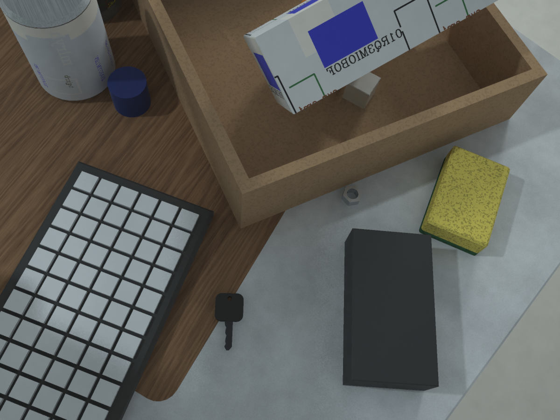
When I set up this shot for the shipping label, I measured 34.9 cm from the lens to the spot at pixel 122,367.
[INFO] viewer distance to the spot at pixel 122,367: 34.9 cm
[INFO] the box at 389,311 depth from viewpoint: 36.1 cm
